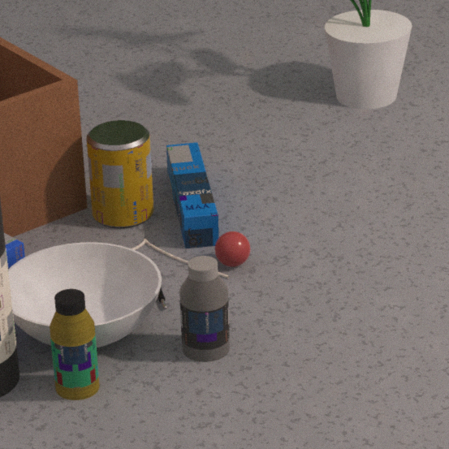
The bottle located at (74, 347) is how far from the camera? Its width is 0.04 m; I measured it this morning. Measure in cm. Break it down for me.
Actual size = 4.0 cm (given)
Edges: (51, 346), (95, 342)
Size in the image = √((95 − 51)² + (346 − 342)²) = 44 px
Focal length ≈ 1660 px
Distance = focal length × actual size / size in the image = 1660 × 4.0 / 44 = 150.9 cm
